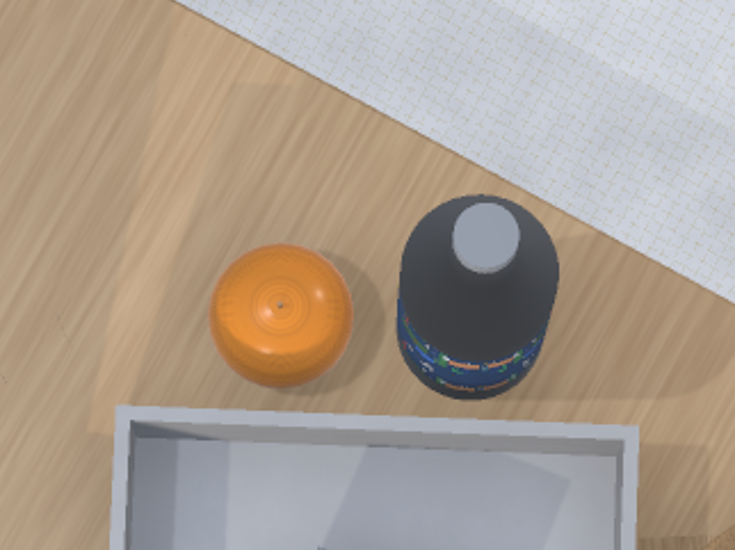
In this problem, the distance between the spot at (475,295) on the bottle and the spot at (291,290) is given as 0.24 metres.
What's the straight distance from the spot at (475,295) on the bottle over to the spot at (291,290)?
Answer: 0.24 metres.
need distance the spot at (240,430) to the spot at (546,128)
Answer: 1.04 metres.
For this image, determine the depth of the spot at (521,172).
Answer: 4.33 metres.
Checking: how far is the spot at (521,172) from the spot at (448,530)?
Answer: 0.96 metres.
